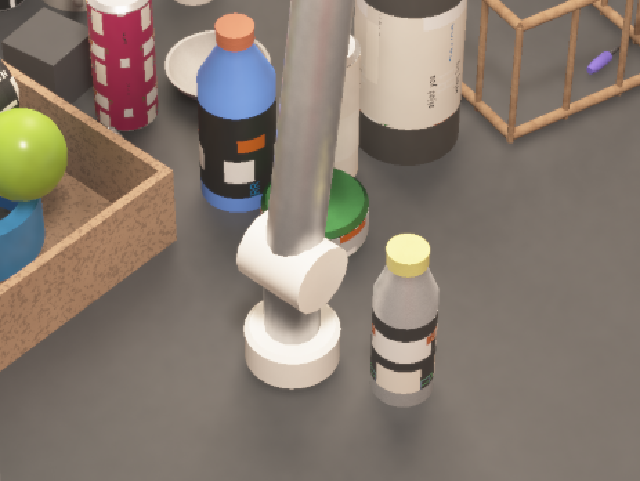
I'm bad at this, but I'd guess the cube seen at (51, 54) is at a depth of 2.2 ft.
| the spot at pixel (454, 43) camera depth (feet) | 5.6 |
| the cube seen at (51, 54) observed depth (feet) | 5.9 |
